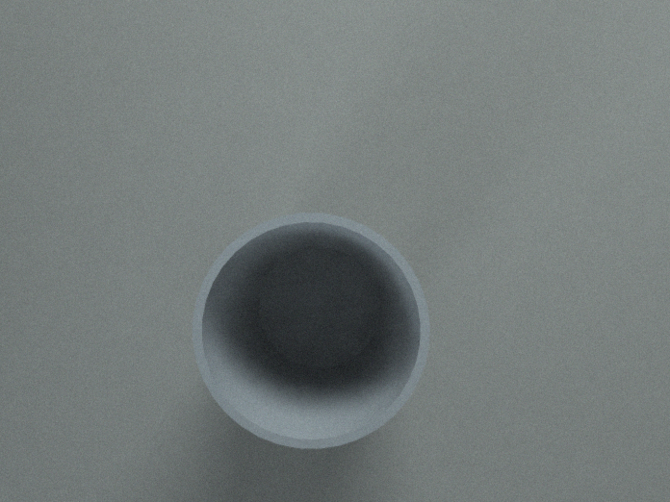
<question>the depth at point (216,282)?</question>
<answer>15.4 in.</answer>
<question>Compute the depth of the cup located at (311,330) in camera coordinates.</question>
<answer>18.5 in.</answer>
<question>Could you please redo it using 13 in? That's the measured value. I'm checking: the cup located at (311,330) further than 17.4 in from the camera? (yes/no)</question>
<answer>No.</answer>
